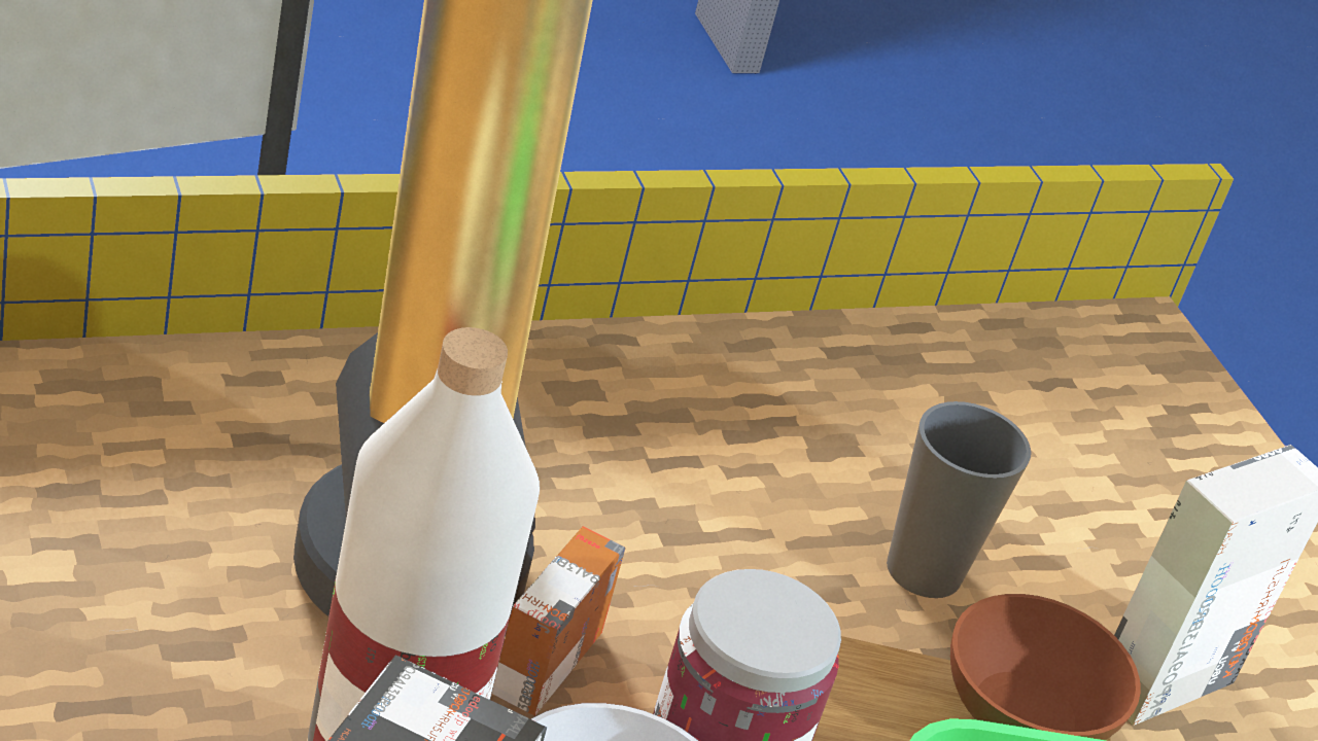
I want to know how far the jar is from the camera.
Roughly 1236 millimeters from the viewpoint.
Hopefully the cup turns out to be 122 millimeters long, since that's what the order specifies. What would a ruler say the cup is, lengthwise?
Maybe 125 millimeters.
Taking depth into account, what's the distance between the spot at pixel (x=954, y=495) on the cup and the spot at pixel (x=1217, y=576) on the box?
Roughly 163 millimeters.
